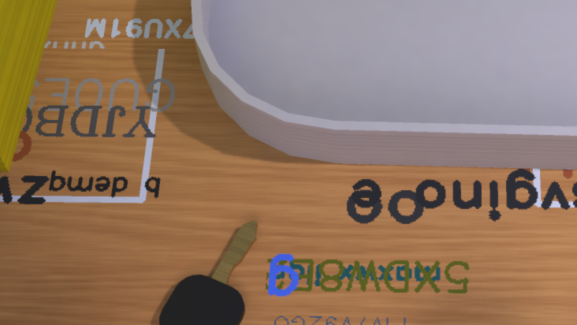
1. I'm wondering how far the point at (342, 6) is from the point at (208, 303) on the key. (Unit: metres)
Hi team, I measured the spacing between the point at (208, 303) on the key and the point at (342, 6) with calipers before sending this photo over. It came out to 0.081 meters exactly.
0.081
